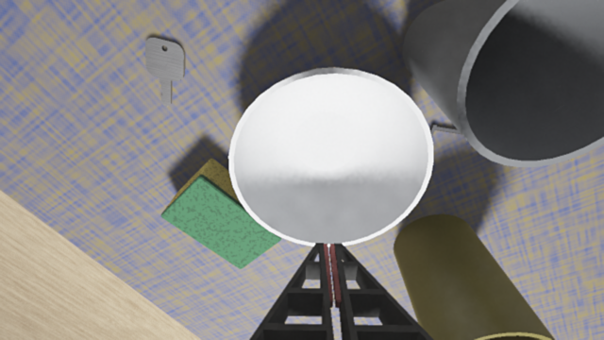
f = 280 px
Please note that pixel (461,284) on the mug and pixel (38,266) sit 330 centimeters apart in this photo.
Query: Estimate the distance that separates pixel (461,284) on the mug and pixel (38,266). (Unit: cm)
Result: 330 centimeters
